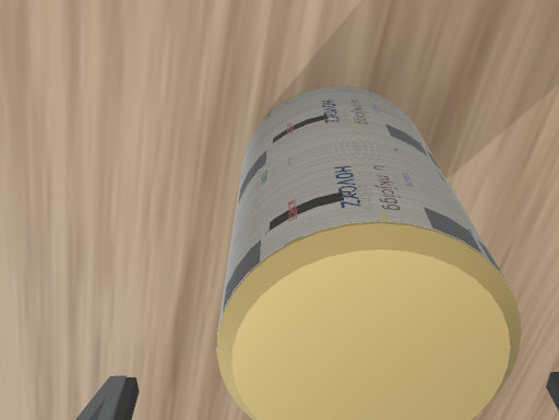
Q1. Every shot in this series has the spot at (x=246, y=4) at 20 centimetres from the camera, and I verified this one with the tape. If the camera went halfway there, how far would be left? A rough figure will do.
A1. That would be 10 centimetres.

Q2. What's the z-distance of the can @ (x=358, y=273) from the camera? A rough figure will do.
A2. The camera sees the can @ (x=358, y=273) at a depth of 12 centimetres.

